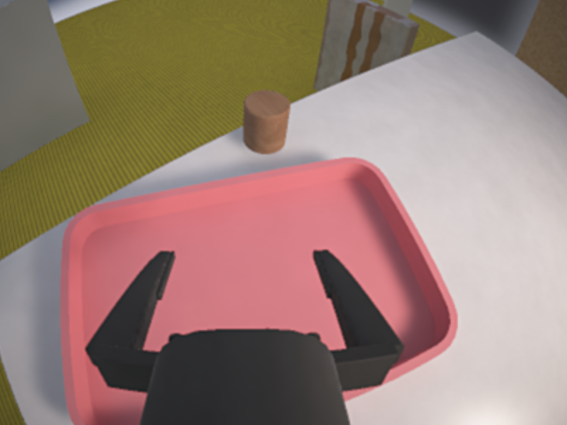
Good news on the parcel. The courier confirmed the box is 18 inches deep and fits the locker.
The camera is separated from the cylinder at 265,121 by 10.4 inches.
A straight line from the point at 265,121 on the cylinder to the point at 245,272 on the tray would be 5.2 inches long.
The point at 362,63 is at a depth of 62.3 inches.
